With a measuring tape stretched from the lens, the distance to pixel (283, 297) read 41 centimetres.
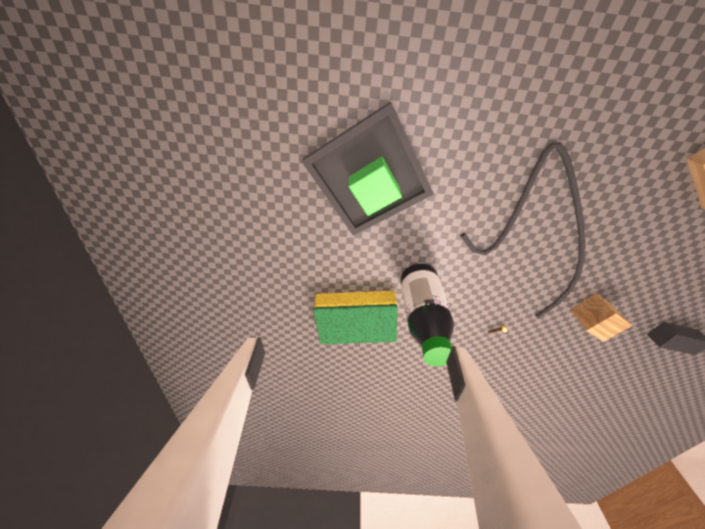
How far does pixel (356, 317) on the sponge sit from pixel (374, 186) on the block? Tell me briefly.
Straight line: 18 centimetres.

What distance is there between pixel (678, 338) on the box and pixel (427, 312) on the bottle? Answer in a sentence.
I get 39 centimetres.

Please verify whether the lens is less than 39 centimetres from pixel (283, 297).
nope

